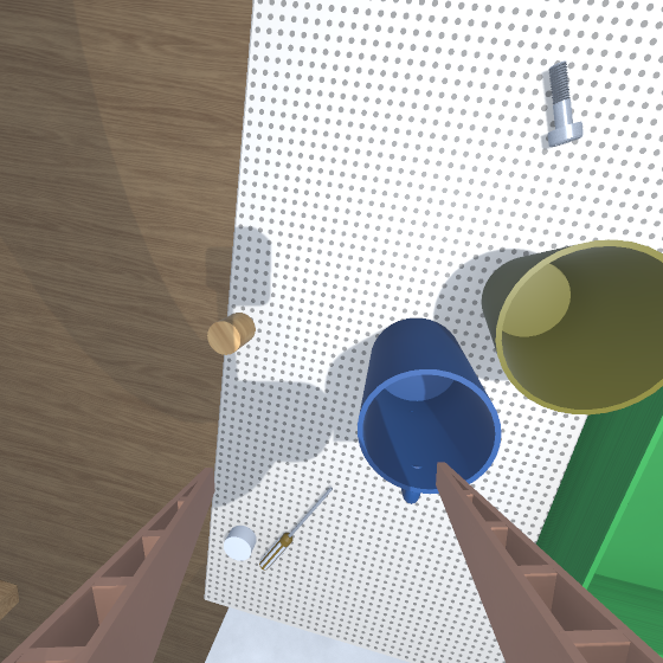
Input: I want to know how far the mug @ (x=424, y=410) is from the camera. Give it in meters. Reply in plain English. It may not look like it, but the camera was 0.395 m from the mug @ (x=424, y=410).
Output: I'll go with the given 0.395 m.
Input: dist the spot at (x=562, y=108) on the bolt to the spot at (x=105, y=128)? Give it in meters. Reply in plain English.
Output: Straight line: 1.592 m.
